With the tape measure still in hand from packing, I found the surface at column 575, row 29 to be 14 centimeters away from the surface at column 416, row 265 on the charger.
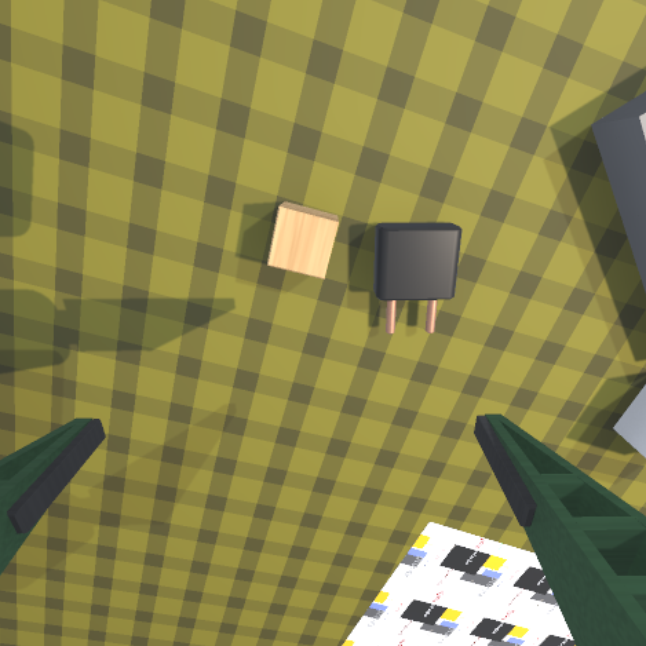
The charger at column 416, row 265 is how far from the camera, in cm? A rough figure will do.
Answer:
about 20 centimeters
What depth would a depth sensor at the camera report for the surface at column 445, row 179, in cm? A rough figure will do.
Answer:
about 20 centimeters
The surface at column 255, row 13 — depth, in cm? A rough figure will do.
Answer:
about 17 centimeters
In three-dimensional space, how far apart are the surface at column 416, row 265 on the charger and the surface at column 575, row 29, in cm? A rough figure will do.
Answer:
14 centimeters
